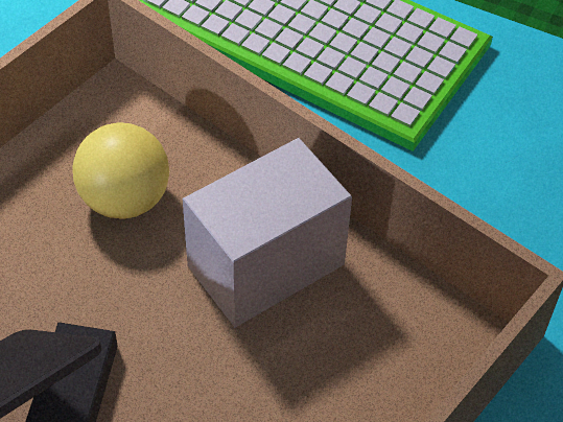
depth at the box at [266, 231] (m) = 0.748
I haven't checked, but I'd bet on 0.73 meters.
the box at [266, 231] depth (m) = 0.748
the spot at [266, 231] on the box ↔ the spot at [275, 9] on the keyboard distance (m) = 0.271
